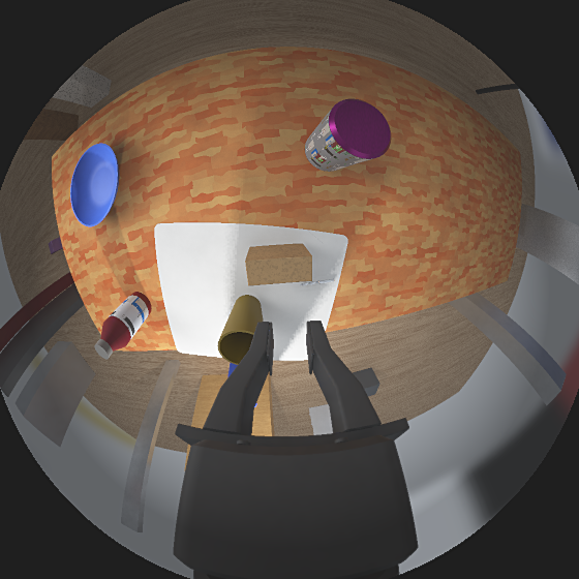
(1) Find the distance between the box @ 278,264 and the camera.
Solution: It's 227 millimeters away.
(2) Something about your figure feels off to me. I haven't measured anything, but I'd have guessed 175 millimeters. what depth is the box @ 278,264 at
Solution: Around 227 millimeters.
